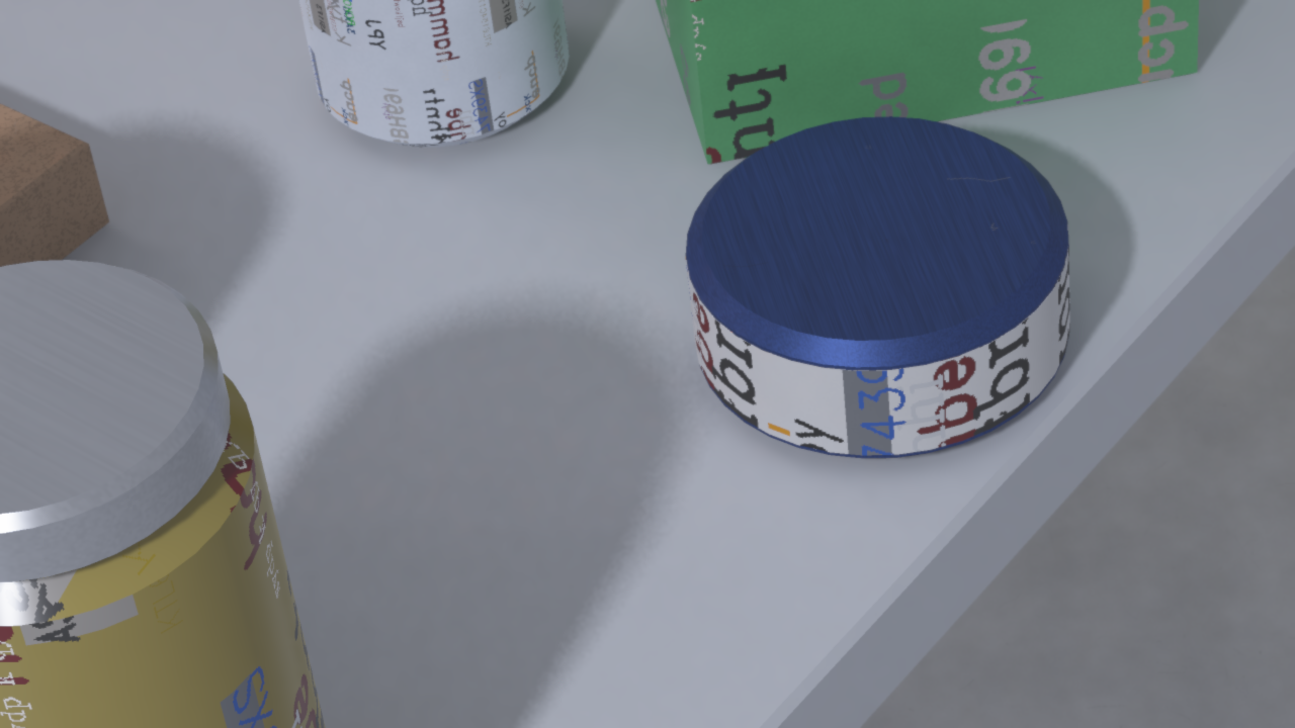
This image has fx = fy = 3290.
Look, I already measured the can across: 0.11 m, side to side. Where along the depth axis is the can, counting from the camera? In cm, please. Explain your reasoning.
Real size = 11.0 cm (as stated)
Edge pixels: (690, 295), (1068, 279)
Size in the image = √((1068 − 690)² + (295 − 279)²) = 378 px
Distance from the camera = focal length × real size / size in the image = 3290 × 11.0 / 378 = 95.7 cm
